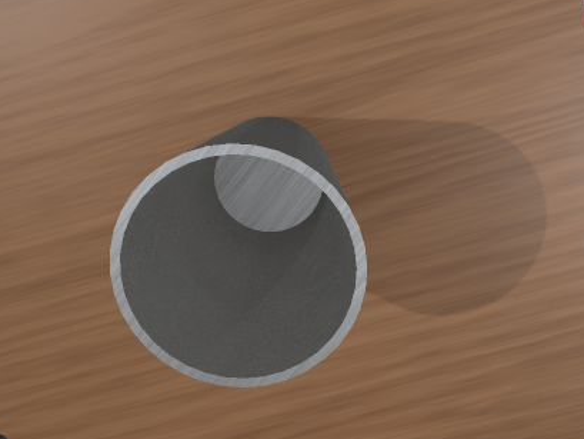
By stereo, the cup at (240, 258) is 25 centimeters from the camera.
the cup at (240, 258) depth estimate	25 centimeters
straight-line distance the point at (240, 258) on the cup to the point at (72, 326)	8 centimeters
